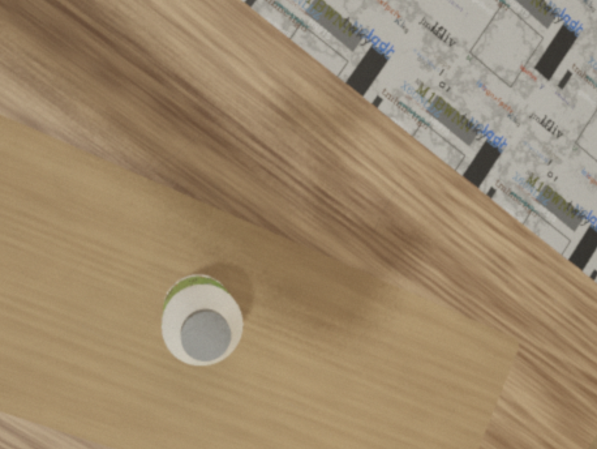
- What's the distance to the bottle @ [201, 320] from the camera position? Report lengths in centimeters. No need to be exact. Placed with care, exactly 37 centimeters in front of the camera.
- 37 centimeters
